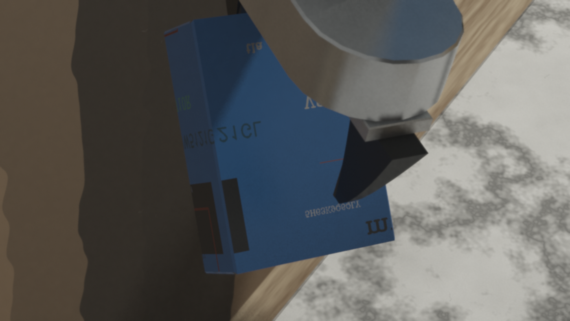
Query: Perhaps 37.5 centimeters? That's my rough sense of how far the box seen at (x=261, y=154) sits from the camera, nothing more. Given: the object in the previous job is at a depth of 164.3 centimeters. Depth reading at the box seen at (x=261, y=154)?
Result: Approx. 50.6 centimeters
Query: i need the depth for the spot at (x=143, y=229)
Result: Approx. 151.1 centimeters
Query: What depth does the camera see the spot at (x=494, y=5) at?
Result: Approx. 243.4 centimeters
